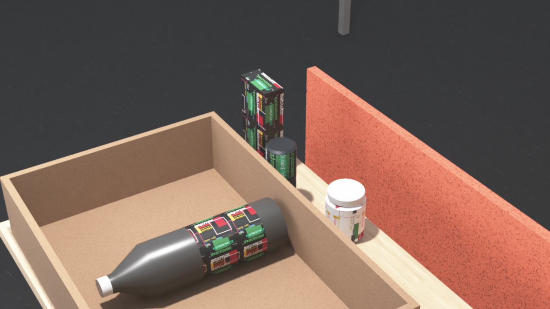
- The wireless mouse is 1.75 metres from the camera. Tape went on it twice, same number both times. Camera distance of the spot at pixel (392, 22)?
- Its depth is about 3.73 metres.
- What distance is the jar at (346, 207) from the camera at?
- 1.46 metres.
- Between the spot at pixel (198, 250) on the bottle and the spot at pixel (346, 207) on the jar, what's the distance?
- roughly 0.26 metres
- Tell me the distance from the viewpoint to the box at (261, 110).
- I'd say 1.58 metres.
